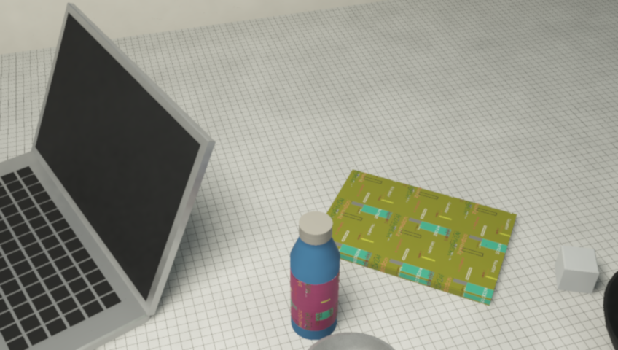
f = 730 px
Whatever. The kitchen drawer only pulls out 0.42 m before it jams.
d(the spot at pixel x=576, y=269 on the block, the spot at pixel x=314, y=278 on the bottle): 0.282 m
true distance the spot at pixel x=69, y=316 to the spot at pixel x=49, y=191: 0.199 m
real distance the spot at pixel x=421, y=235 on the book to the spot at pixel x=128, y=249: 0.318 m
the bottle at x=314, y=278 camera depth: 0.657 m
